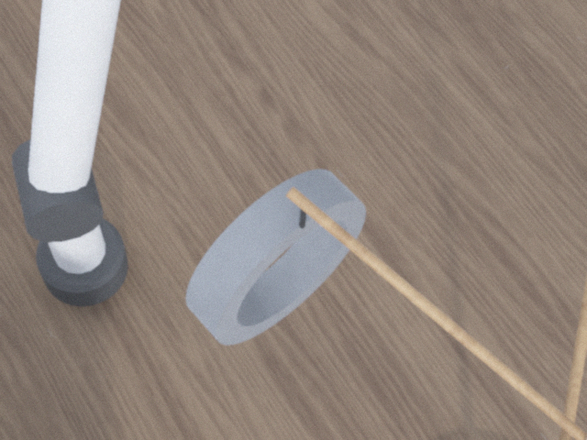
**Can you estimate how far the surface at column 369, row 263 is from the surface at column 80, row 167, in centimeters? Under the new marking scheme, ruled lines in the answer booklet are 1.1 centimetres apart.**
Estimated: 25.4 centimetres.

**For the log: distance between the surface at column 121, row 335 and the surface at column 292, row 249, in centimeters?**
The distance is about 26.6 centimetres.

